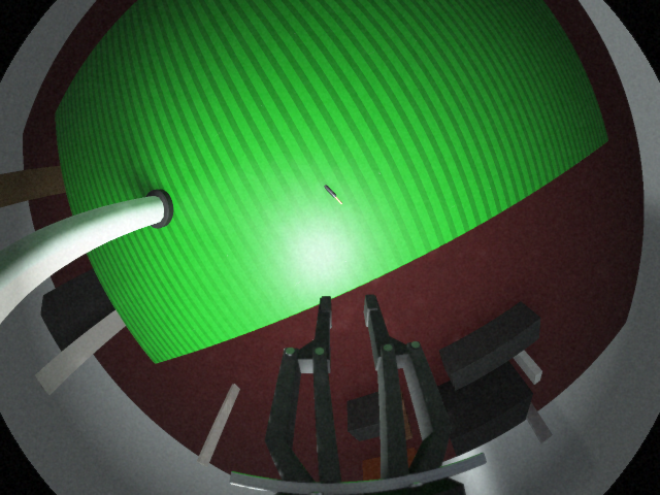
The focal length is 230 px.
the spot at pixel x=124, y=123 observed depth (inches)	14
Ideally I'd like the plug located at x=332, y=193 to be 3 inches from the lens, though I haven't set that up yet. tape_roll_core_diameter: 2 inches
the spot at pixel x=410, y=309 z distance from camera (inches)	57
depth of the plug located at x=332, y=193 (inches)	16
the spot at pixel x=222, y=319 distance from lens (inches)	20
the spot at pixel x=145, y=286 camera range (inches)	19
